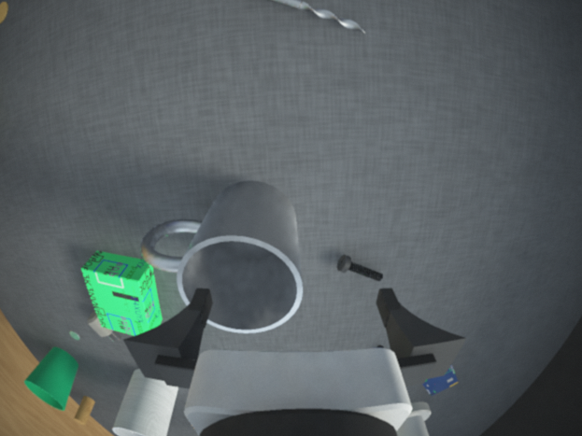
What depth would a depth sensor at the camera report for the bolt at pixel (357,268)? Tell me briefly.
Looks like 23.3 cm.
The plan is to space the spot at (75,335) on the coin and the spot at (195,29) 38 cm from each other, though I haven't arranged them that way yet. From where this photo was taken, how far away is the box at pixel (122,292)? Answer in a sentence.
Its depth is about 21.5 cm.
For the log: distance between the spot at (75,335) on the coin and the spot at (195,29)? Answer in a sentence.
My estimate is 40.5 cm.
